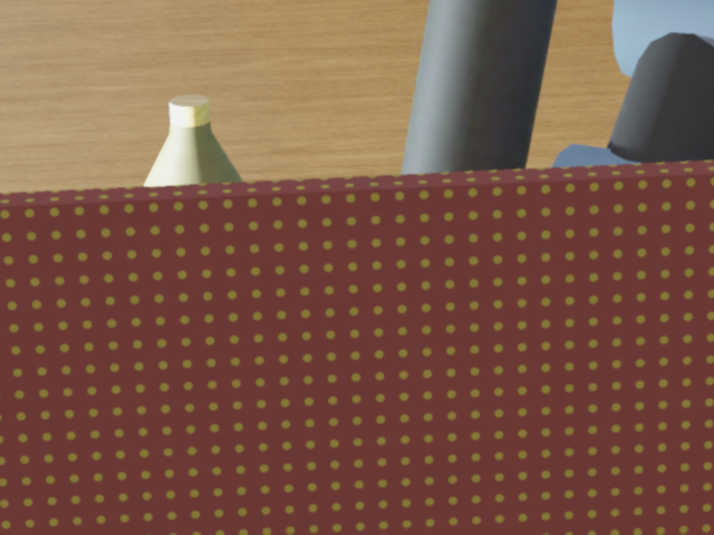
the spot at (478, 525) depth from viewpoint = 4.6 feet.
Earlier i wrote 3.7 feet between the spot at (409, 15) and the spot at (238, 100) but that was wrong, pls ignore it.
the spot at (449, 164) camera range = 5.7 feet.
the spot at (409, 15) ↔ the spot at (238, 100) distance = 2.1 feet.
